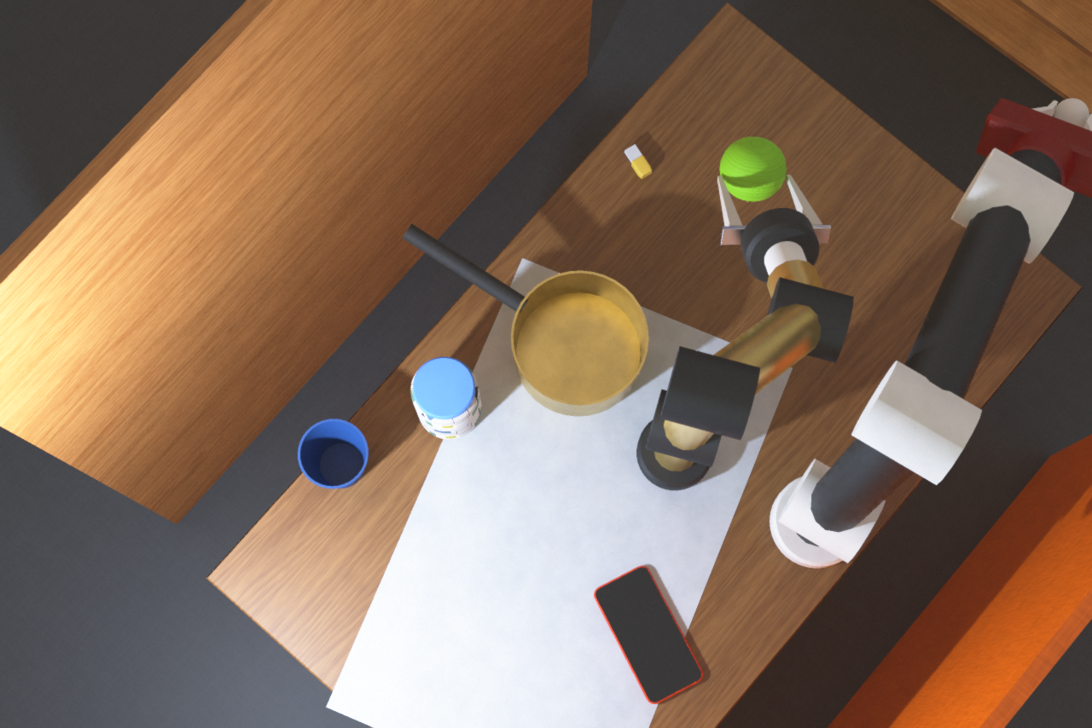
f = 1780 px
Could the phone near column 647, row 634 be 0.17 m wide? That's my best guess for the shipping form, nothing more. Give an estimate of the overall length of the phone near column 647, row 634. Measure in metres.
0.16 m
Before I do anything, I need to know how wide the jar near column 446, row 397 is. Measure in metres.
0.08 m
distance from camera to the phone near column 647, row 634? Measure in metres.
2.21 m
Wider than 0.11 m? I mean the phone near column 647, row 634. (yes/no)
No
